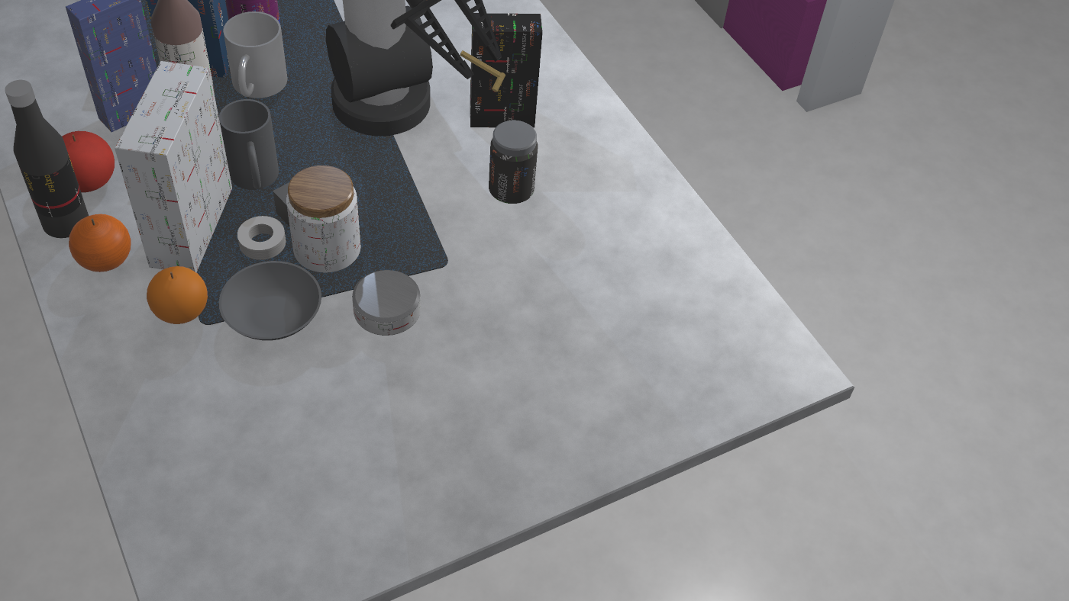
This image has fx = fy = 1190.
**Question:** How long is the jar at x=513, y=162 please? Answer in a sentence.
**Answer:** The true length of the jar at x=513, y=162, not its pixel size, is 0.11 m.

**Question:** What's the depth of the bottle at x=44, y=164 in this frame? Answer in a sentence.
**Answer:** The camera sees the bottle at x=44, y=164 at a depth of 1.47 m.

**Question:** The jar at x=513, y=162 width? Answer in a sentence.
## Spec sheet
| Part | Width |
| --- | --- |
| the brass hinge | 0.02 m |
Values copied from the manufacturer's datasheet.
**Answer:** The physical width of the jar at x=513, y=162 comes out to 0.06 m.

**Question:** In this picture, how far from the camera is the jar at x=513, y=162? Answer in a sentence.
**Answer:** Seen from the camera, the jar at x=513, y=162 lies at a depth of 1.59 m.

